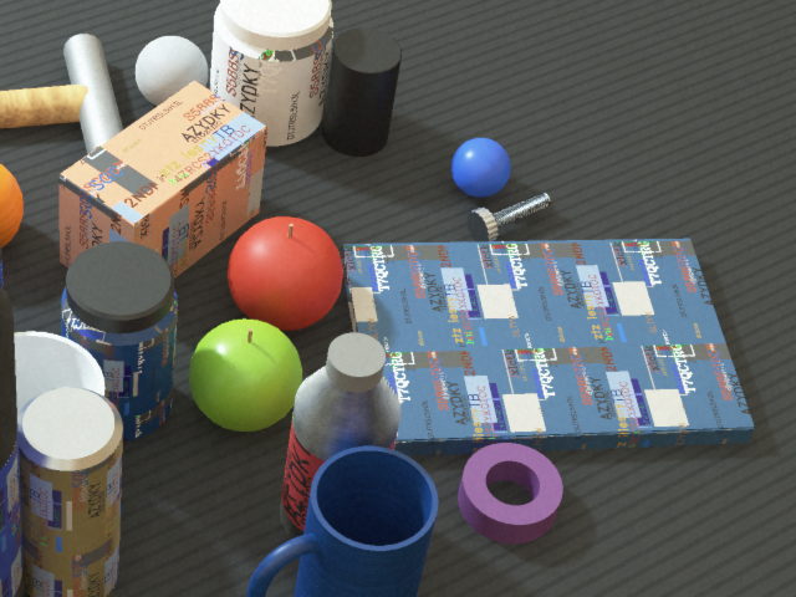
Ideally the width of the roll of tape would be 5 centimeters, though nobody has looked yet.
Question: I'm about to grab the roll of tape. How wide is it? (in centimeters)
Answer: The roll of tape: about 5.8 centimeters.

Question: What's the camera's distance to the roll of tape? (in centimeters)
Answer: It's about 105.1 centimeters away.

